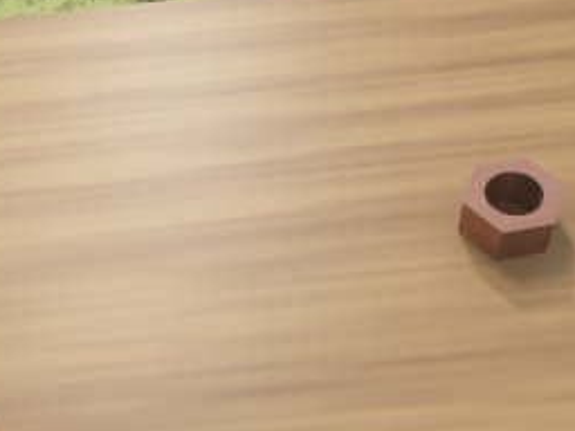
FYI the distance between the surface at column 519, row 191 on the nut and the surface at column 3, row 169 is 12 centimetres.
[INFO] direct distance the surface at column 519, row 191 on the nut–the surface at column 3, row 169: 12 centimetres
